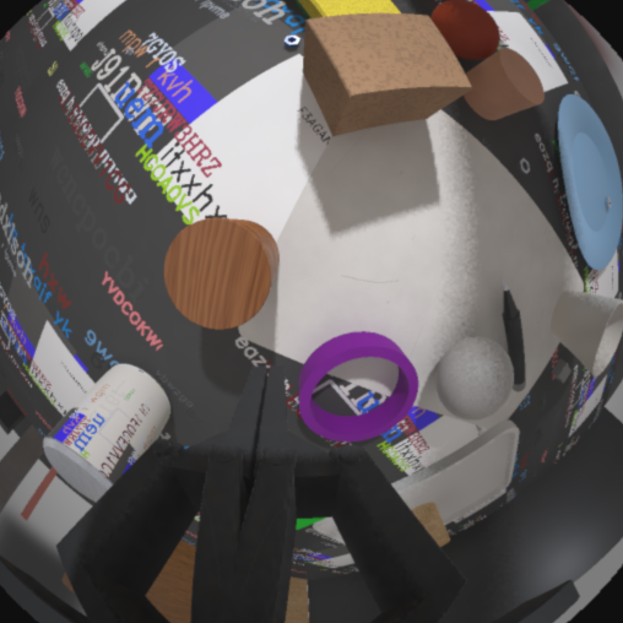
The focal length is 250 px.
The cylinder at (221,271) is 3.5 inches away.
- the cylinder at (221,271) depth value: 3.5 inches.
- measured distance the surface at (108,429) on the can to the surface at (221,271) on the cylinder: 4.5 inches.
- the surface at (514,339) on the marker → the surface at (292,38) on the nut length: 10.1 inches.
